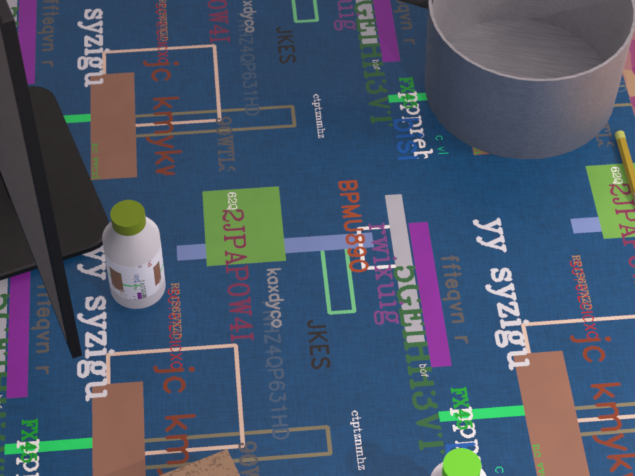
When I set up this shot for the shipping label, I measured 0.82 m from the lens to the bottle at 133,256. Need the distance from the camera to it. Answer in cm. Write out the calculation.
Depth: about 82.0 cm (as stated)
Answer: 82.0 cm
